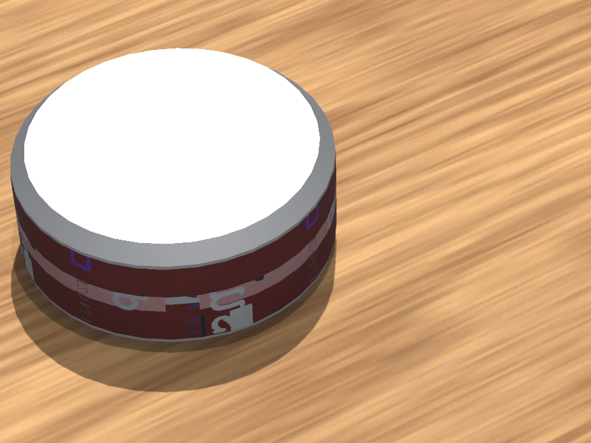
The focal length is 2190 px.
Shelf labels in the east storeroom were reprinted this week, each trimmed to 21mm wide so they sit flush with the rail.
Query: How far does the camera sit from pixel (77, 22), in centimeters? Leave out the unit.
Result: 66.2
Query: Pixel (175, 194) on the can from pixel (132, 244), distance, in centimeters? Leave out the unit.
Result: 2
